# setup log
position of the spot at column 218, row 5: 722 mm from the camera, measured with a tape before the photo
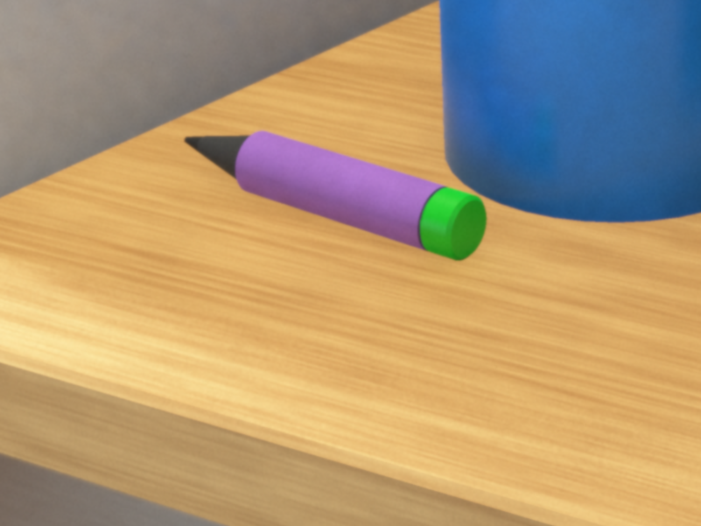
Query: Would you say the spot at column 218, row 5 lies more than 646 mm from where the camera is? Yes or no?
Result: yes
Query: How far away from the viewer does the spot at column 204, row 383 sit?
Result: 566 mm
